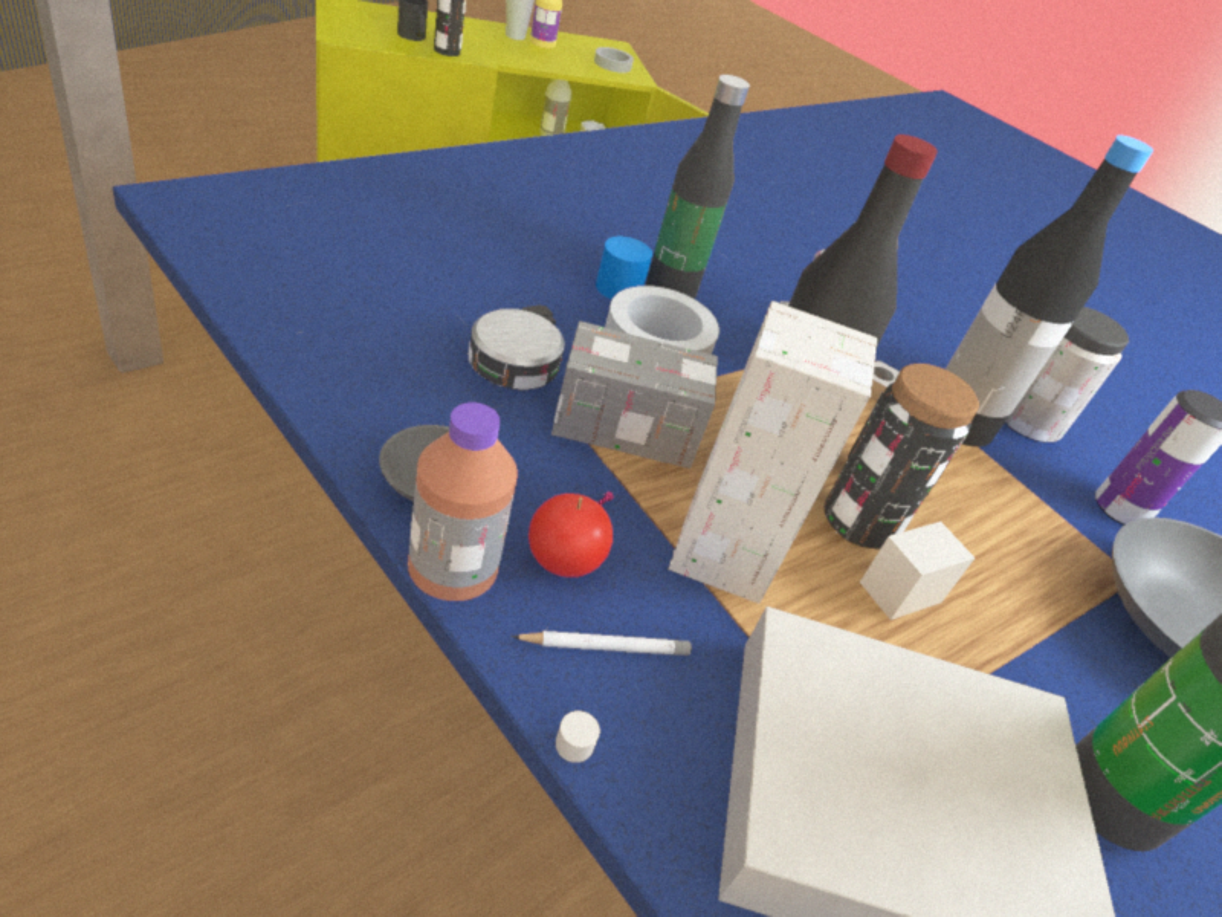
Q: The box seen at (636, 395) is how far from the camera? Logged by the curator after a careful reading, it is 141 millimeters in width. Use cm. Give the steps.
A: Actual size = 14.1 cm (your figure)
Edge pixels: (564, 377), (711, 414)
Size in pixels = √((711 − 564)² + (414 − 377)²) = 152 px
Focal length ≈ 870 px
Depth = focal length × actual size / size in pixels = 870 × 14.1 / 152 = 80.7 cm
